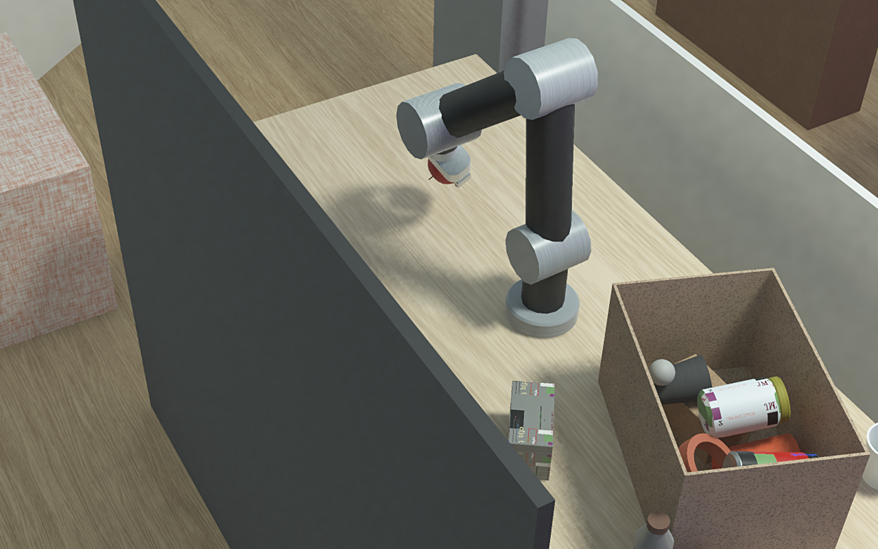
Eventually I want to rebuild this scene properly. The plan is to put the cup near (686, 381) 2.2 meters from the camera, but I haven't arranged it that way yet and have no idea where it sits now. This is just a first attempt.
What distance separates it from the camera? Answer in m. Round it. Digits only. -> 2
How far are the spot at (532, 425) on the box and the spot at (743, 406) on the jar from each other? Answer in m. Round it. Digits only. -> 0.3
